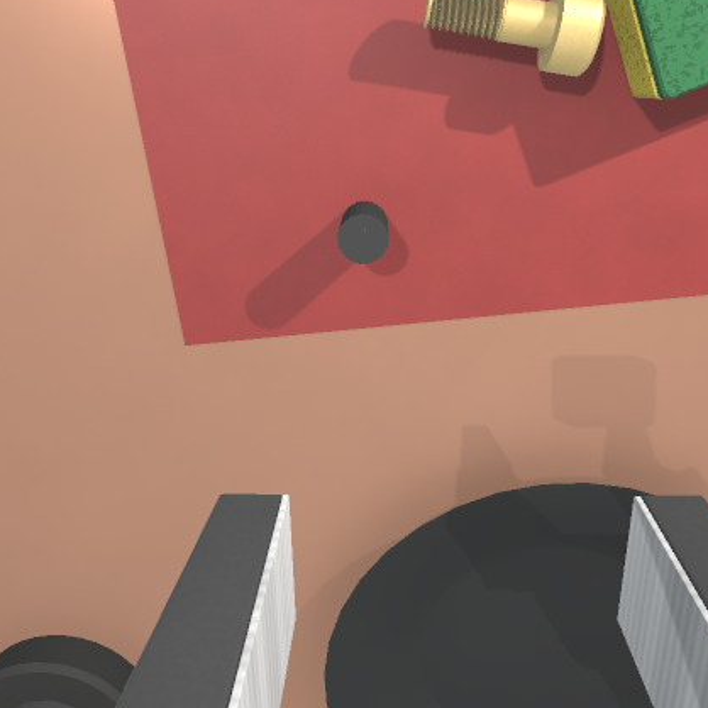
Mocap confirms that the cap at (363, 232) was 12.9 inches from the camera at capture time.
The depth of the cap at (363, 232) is 12.9 inches.
